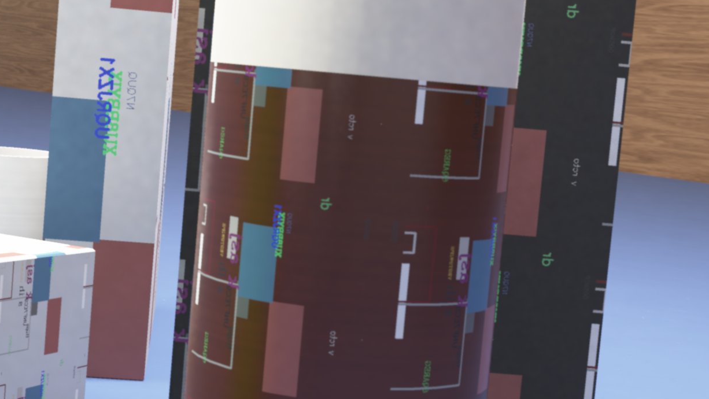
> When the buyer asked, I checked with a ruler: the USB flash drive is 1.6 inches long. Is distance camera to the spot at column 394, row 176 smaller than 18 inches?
Yes.
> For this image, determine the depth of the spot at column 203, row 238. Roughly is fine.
16 inches.
